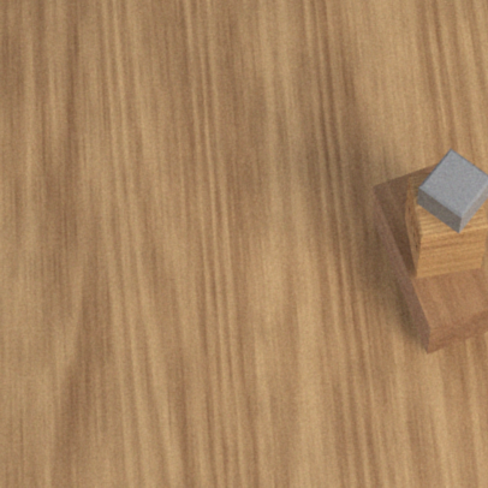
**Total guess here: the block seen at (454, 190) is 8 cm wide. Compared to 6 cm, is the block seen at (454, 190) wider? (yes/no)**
No.

